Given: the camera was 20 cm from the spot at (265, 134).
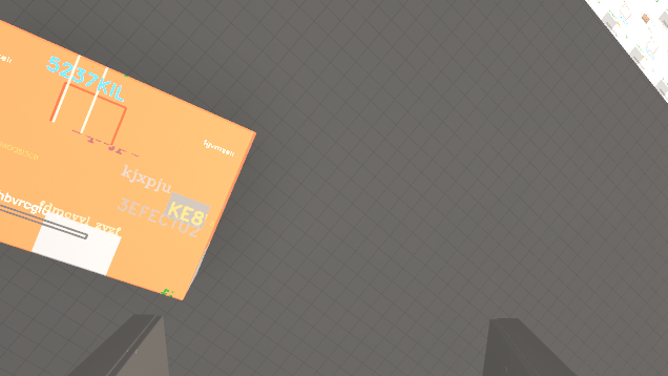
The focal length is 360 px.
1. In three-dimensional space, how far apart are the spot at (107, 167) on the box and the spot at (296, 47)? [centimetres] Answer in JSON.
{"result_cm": 11}
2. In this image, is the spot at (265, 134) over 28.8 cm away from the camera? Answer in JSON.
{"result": false}
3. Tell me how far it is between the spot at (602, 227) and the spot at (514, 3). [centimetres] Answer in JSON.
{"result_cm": 15.8}
